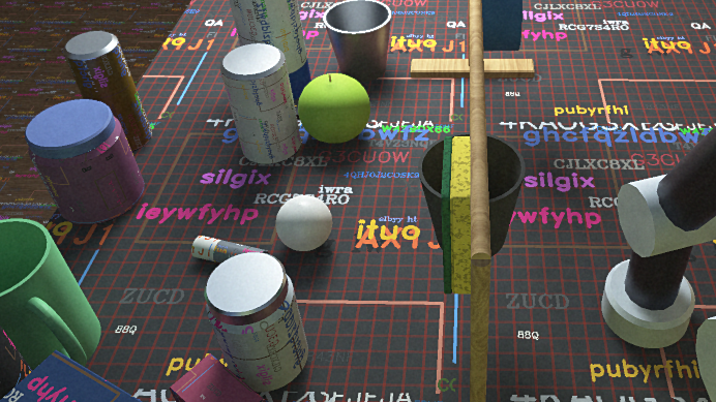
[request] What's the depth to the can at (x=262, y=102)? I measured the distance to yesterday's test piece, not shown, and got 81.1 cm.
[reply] The can at (x=262, y=102) sits 71.4 cm from the camera.
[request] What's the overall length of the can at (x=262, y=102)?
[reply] The span of the can at (x=262, y=102) along its longest direction is 13.2 cm.
